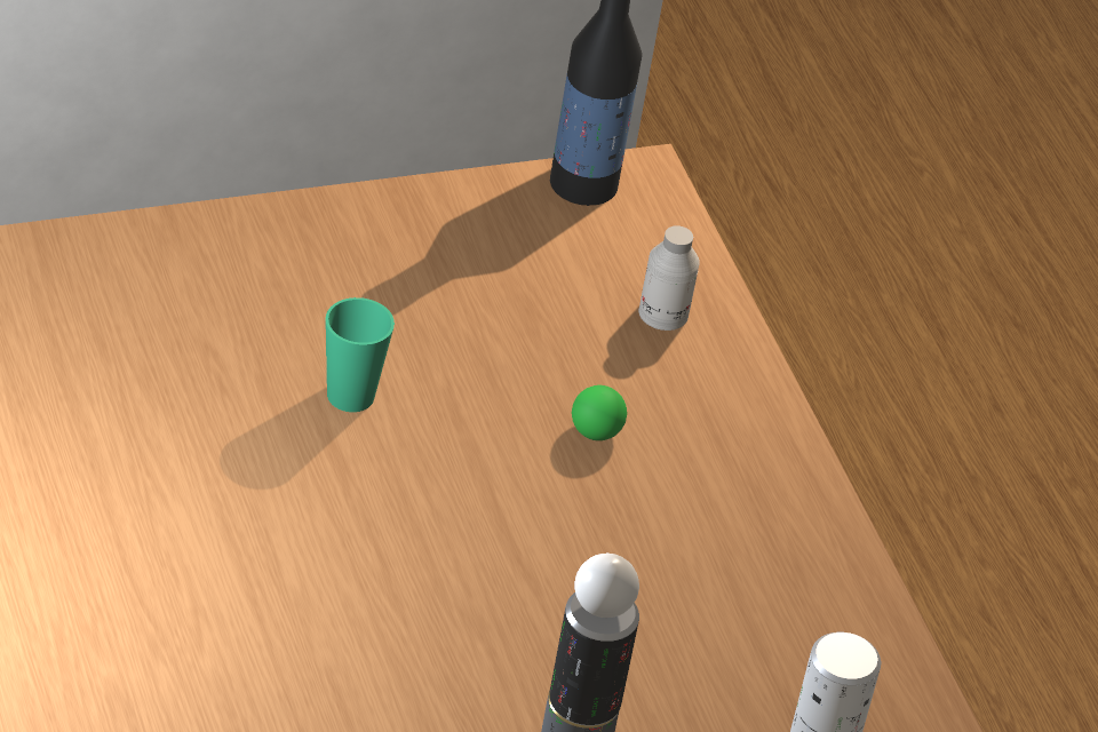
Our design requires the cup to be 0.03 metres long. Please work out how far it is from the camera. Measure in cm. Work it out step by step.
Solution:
Actual span: about 11.6 cm
Edge pixels: (360, 297), (360, 411)
Span in the image = 411 - 297 = 114 px
Focal length: about 3680 px
Distance = focal length * actual span / span in the image = 3680 * 11.6 / 114 = 374.5 cm
